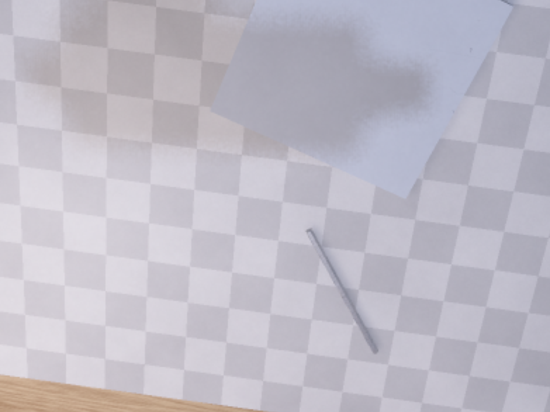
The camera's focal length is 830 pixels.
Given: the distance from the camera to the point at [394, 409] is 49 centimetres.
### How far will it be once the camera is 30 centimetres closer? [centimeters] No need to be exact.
19 centimetres

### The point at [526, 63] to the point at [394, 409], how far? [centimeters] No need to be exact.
approx. 22 centimetres

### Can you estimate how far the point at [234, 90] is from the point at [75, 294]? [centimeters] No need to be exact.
approx. 16 centimetres

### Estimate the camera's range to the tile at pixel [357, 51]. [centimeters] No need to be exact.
approx. 40 centimetres

